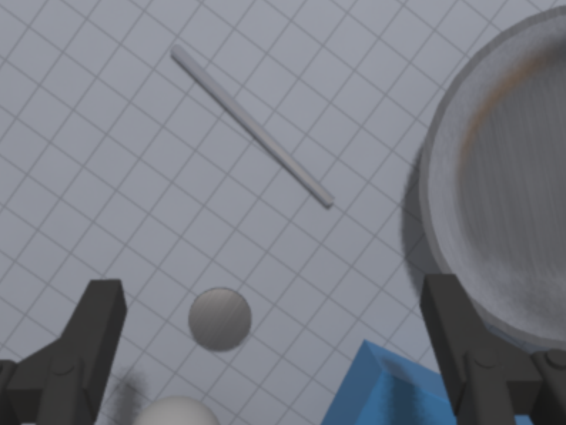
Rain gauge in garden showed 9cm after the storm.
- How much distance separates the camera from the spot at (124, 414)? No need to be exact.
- about 21cm
